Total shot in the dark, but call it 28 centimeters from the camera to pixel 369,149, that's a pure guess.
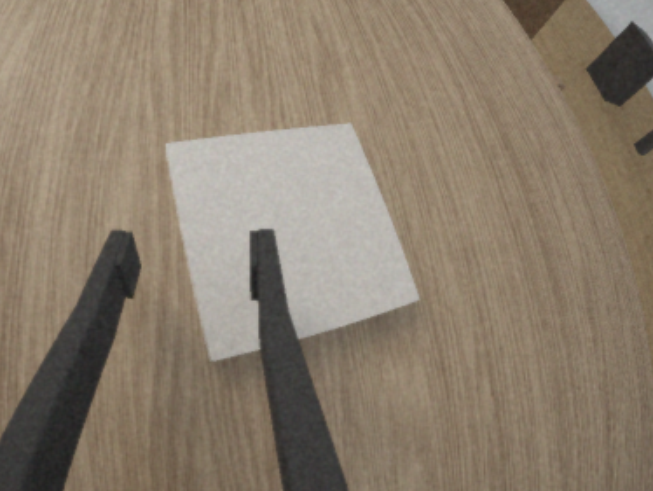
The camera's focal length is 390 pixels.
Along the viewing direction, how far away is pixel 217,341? 12.2 centimeters
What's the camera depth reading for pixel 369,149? 18.2 centimeters
